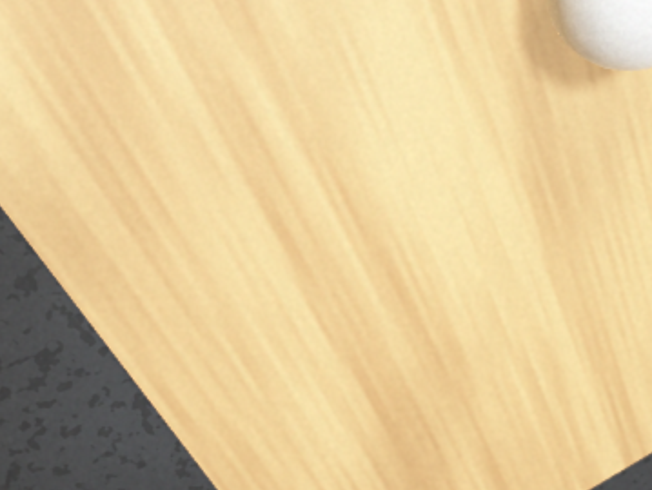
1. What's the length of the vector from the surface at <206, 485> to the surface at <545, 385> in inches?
roughly 4.5 inches
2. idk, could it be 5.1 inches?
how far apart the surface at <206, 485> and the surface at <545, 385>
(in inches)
roughly 4.5 inches
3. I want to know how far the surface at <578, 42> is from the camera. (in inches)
roughly 8.8 inches
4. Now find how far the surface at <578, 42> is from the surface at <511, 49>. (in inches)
roughly 1.1 inches
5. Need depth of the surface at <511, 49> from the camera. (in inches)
roughly 9.8 inches
